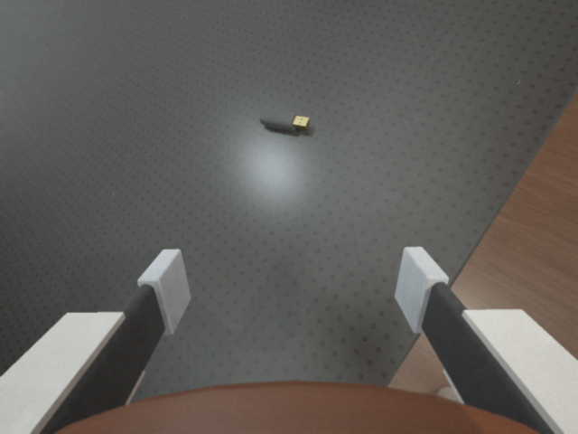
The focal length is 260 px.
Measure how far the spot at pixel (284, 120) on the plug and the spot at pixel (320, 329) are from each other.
165 mm

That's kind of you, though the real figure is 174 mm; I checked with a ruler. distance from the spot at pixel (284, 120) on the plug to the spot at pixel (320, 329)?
174 mm

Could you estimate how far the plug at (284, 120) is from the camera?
234 mm

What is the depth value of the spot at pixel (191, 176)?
260 mm

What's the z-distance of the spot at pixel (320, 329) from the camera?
184 mm

